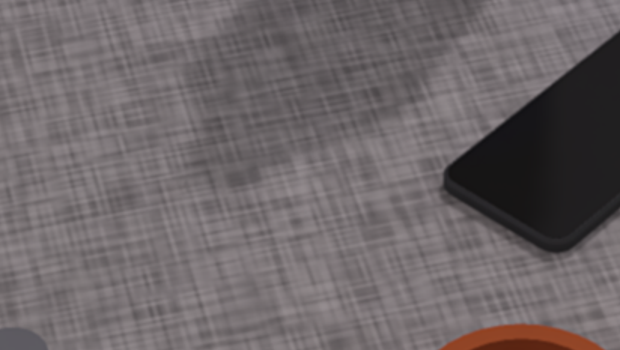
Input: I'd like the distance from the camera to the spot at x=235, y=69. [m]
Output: 1.333 m from the camera.
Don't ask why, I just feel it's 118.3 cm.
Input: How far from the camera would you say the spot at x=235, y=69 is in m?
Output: It's 1.333 m away.
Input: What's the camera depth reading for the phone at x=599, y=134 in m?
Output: 1.28 m from the camera.
